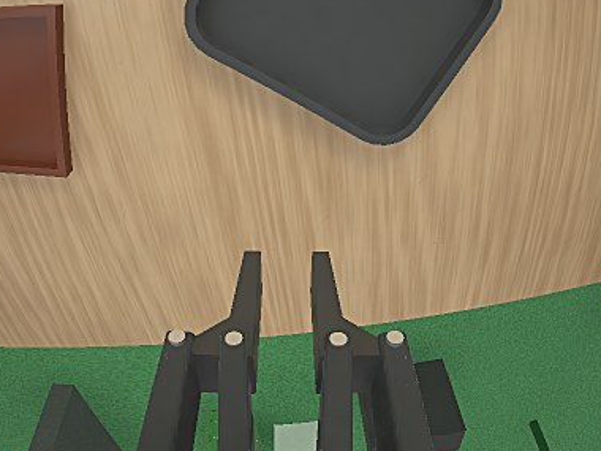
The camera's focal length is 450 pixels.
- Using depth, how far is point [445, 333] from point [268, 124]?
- My estimate is 1764 millimetres.
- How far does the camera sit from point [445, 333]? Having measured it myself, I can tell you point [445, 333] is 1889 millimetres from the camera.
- No need to estimate: it's 1889 millimetres.
